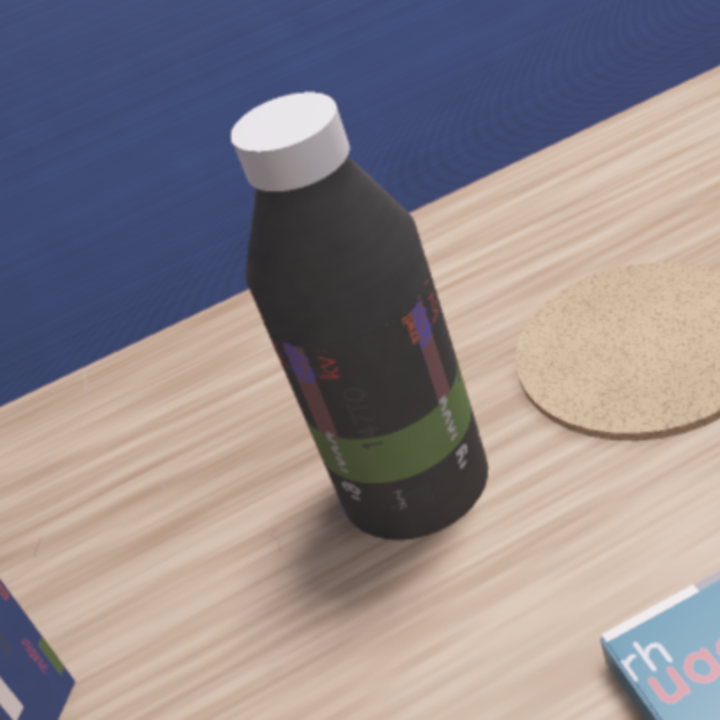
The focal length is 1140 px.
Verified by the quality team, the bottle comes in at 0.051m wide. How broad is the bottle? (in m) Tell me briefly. The true width of the bottle is 0.051m.
